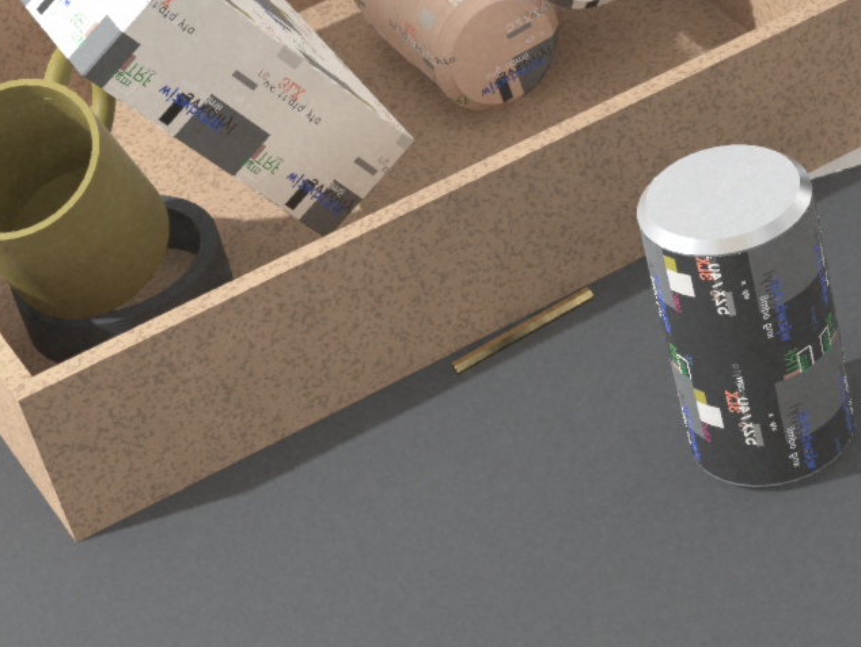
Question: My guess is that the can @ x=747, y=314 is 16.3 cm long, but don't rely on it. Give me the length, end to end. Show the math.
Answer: Depth ≈ 115.0 cm
Endpoints: (714, 149), (781, 484)
Span in pixels = √((781 - 714)² + (484 - 149)²) = 342 px
Focal length ≈ 3030 px
True span = depth × span in pixels / focal length = 115.0 × 342 / 3030 = 13.0 cm
